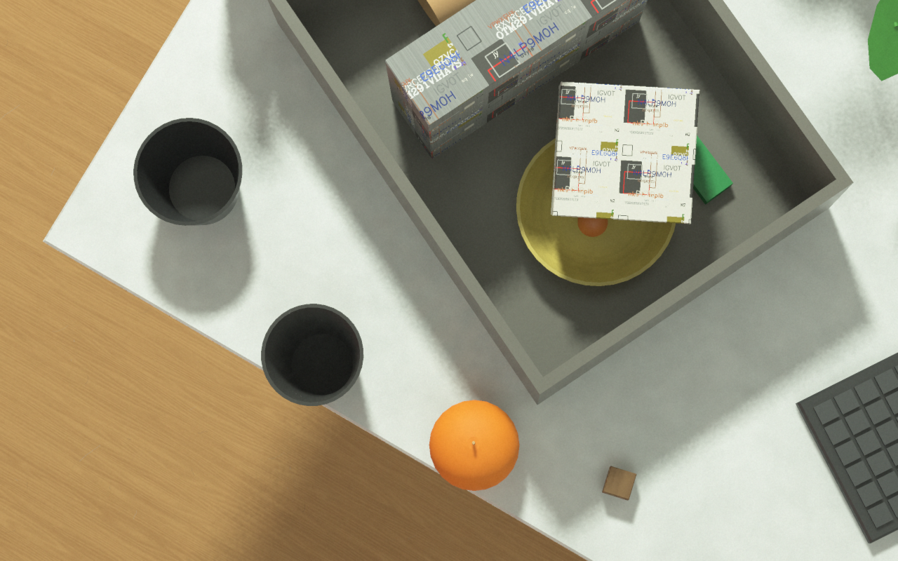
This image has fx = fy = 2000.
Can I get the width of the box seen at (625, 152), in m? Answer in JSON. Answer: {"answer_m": 0.11}
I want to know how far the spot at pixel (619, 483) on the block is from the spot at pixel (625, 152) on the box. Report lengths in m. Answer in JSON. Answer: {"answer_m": 0.28}
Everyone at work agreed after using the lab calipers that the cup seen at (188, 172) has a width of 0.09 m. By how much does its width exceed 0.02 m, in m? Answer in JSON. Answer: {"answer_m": 0.07}
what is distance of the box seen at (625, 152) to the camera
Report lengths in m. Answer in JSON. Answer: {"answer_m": 1.58}
